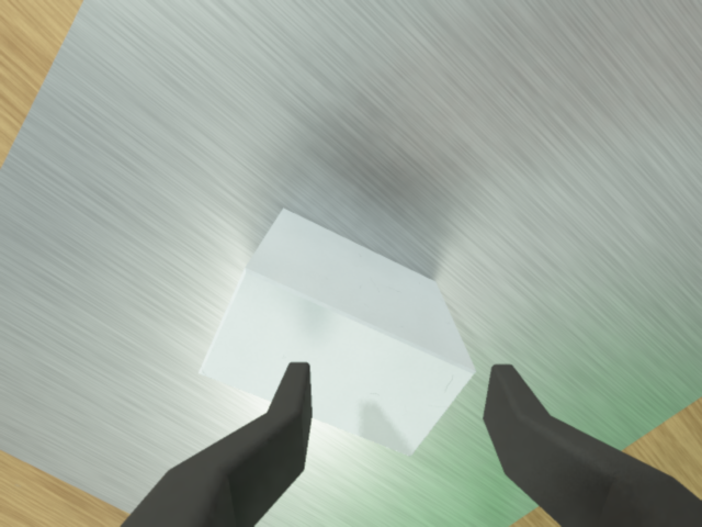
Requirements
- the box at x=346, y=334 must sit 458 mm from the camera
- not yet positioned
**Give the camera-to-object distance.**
107 mm

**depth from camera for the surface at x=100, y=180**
153 mm

